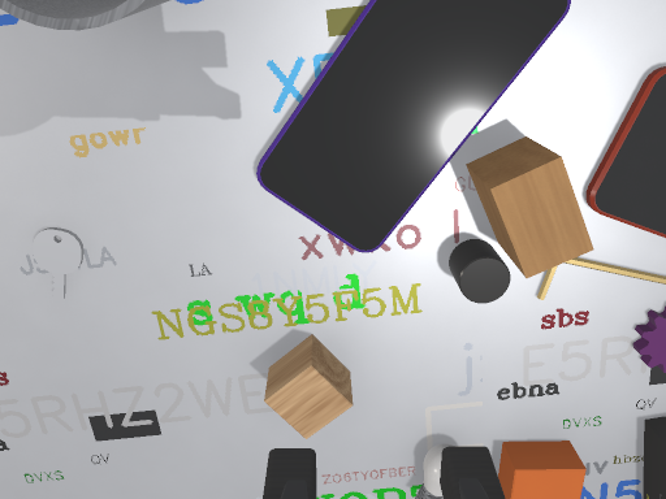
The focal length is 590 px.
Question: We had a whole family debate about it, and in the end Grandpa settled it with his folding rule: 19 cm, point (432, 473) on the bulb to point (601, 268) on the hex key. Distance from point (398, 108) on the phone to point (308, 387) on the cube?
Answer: 18.7 cm

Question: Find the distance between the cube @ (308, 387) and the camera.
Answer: 38.5 cm

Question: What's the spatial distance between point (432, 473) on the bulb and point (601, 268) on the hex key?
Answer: 19 cm

